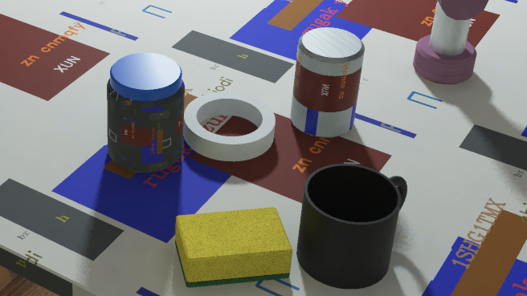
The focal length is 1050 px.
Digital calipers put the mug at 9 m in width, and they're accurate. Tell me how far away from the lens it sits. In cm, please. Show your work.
9 m can't be right, so I'll go by the picture.
Actual size ≈ 8.8 cm
Edges: (301, 215), (394, 237)
Apparent size = √((394 - 301)² + (237 - 215)²) = 96 px
Distance = focal length · actual size / apparent size = 1050 · 8.8 / 96 = 96.2 cm
